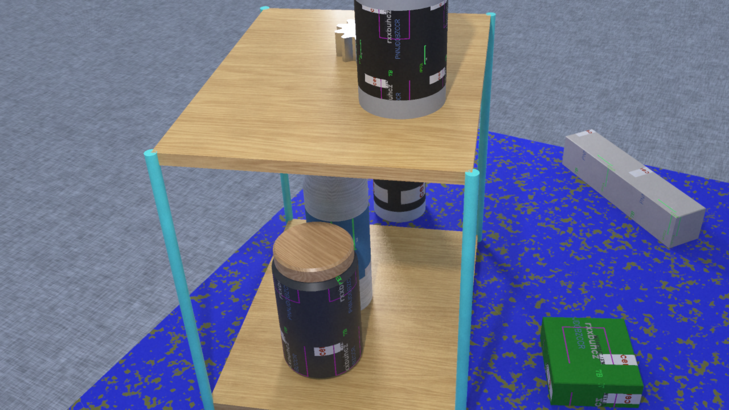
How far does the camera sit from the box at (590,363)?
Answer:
664 mm
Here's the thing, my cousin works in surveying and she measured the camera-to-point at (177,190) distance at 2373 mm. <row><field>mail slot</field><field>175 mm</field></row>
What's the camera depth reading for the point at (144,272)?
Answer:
2046 mm
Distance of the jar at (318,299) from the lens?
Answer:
615 mm
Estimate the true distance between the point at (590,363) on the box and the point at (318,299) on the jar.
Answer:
242 mm
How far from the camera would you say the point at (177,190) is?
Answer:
2373 mm
